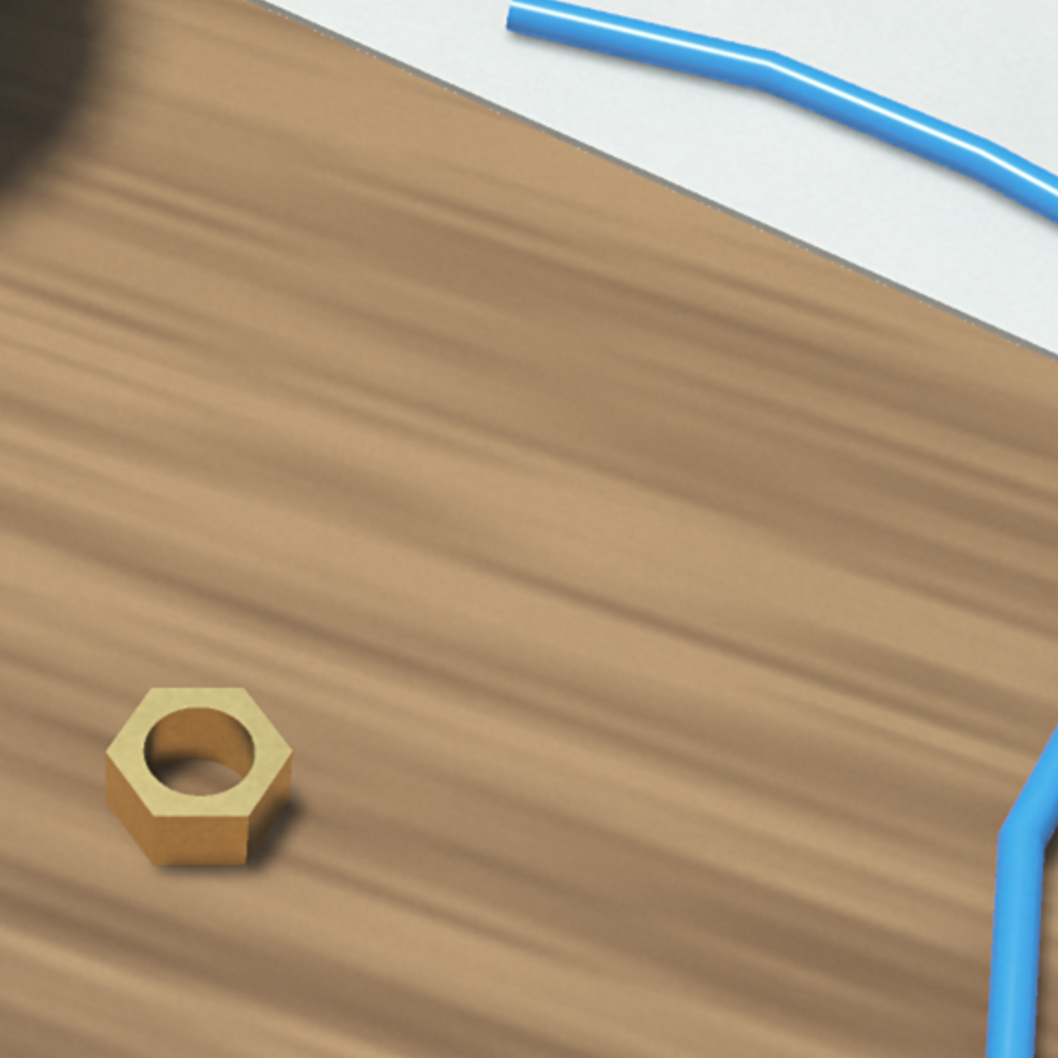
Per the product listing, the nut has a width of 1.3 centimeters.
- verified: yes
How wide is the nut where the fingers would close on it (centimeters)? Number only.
1.3

